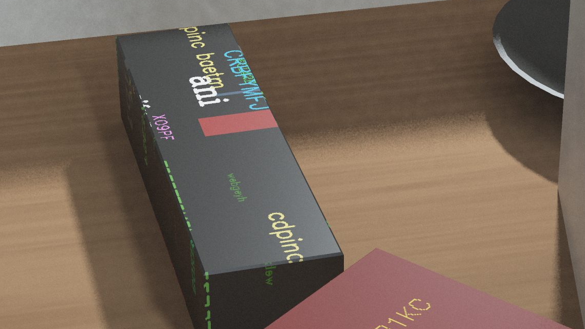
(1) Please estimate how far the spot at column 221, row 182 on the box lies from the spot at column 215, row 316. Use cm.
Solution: 6 cm
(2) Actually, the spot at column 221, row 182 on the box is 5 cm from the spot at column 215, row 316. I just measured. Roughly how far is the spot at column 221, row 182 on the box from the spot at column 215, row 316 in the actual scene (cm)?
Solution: 5 cm
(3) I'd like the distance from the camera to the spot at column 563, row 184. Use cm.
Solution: 58 cm
